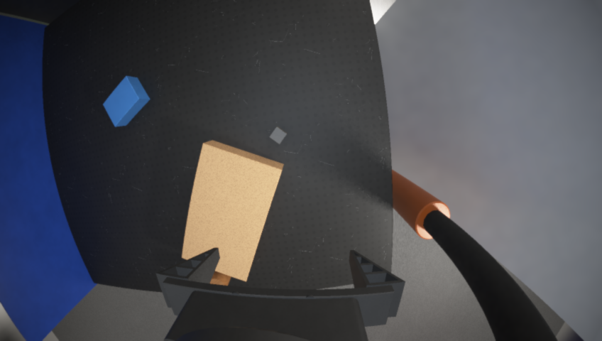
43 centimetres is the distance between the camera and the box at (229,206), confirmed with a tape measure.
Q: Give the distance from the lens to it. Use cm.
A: 43 centimetres.
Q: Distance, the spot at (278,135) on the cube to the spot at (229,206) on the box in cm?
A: Roughly 15.5 centimetres.
